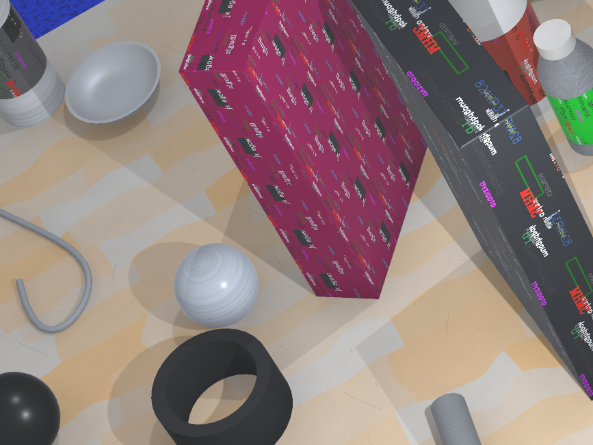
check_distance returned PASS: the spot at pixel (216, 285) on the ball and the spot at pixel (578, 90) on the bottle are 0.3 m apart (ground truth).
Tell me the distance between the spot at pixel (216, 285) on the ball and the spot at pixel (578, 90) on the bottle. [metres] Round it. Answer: 0.3 m.
